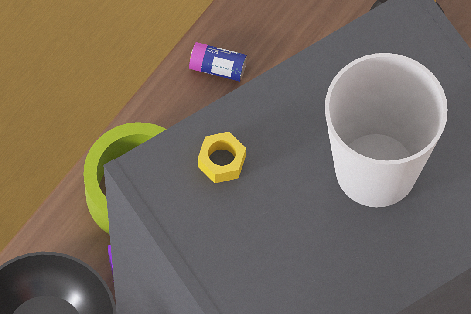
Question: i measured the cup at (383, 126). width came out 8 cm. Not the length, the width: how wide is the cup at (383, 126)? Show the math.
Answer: Actual size ≈ 8.0 cm, as given
No estimate is needed, so the answer is 8.0 cm.
